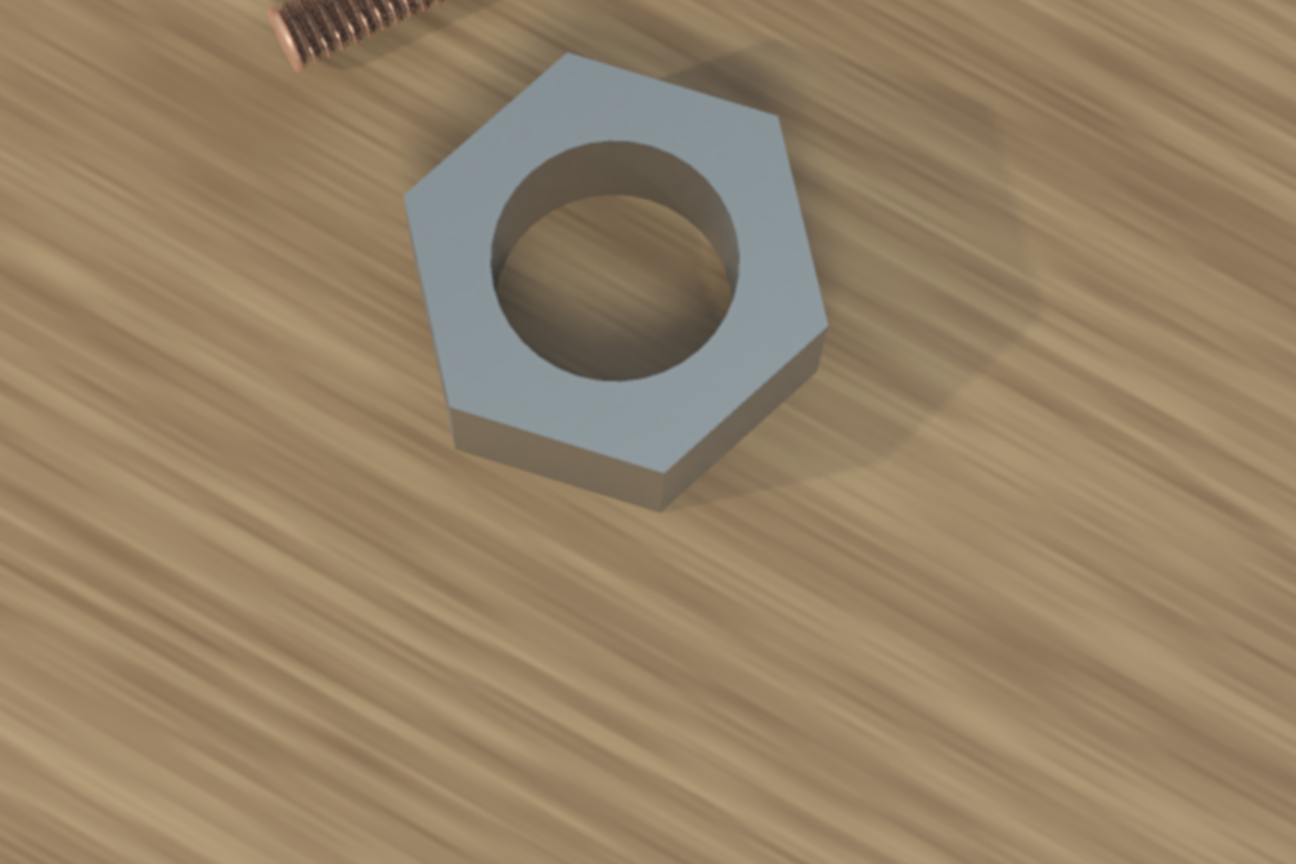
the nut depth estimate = 43 centimeters
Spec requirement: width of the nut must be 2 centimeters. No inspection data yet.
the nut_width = 4 centimeters
